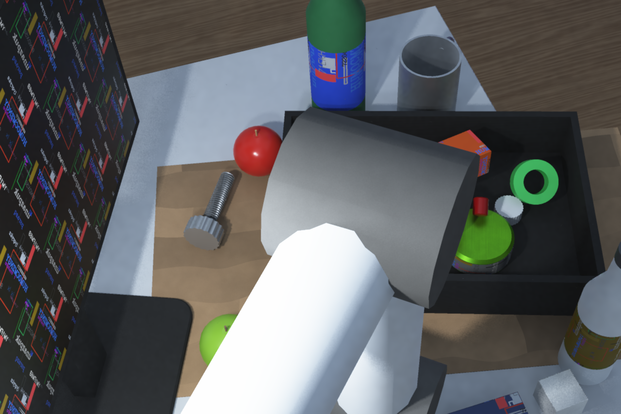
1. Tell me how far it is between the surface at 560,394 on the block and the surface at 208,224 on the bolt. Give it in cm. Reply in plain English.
I get 46cm.
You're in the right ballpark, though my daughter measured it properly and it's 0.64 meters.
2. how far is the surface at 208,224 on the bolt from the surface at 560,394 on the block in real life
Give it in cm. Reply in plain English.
From what you told me, 64cm.
